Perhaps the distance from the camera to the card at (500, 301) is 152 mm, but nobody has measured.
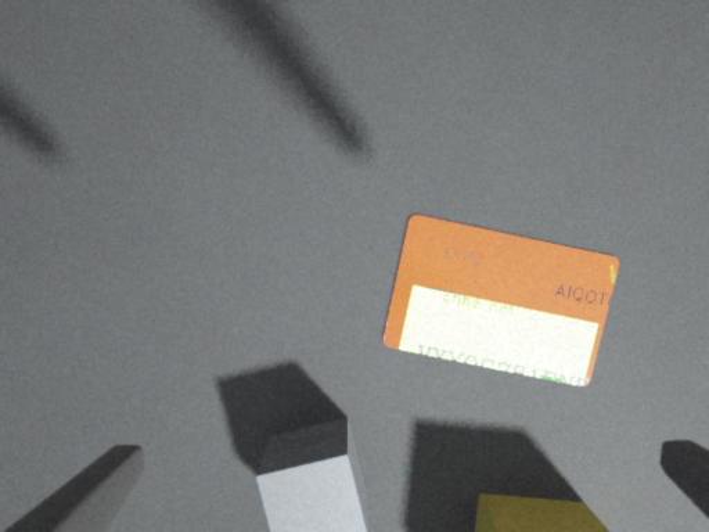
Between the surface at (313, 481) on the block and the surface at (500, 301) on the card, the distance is 98 mm.
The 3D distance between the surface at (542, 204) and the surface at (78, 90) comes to 186 mm.
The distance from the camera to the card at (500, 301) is 187 mm.
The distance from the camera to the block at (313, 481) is 159 mm.
